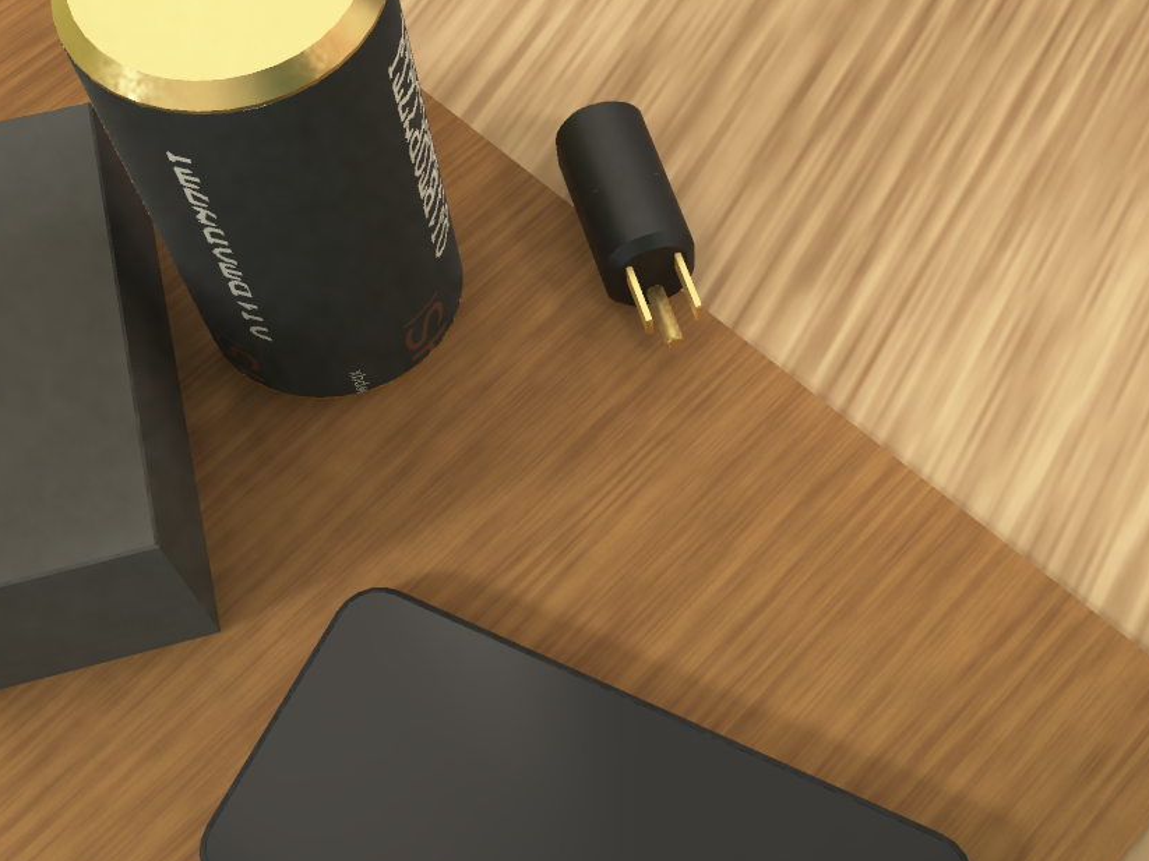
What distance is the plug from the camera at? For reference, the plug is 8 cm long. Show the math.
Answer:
True size = 8.0 cm (as stated)
Edge pixels: (589, 106), (679, 344)
Apparent size = √((679 − 589)² + (344 − 106)²) = 254 px
Focal length ≈ 1670 px
Depth = focal length × true size / apparent size = 1670 × 8.0 / 254 = 52.6 cm
